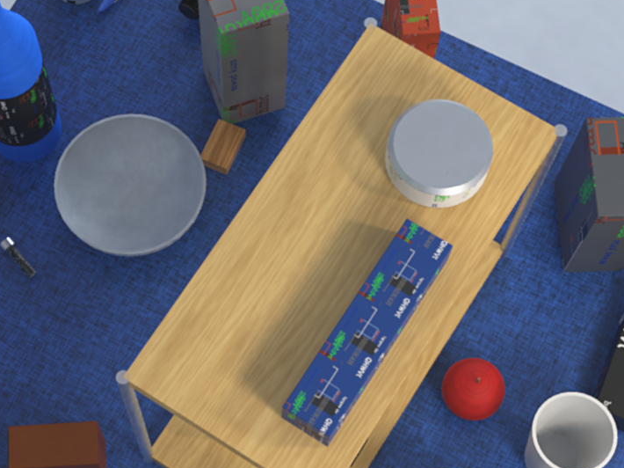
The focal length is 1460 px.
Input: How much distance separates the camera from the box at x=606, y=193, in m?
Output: Depth: 1.36 m.
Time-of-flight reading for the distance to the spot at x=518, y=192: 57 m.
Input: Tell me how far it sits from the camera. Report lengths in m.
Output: 57 m can't be right. It looks like about 1.21 m.
